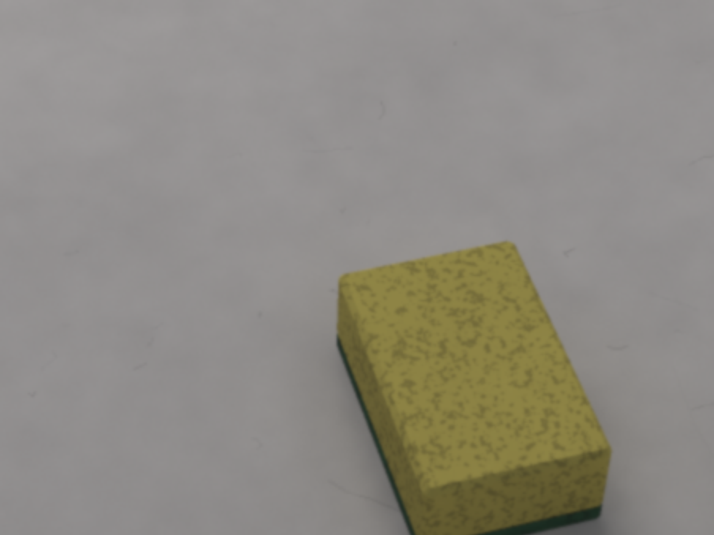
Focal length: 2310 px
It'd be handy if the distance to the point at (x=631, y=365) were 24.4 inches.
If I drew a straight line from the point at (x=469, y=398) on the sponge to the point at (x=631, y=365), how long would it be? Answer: The segment joining the point at (x=469, y=398) on the sponge and the point at (x=631, y=365) has a length of 3.2 inches.
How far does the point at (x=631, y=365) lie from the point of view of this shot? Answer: The camera is separated from the point at (x=631, y=365) by 30.4 inches.
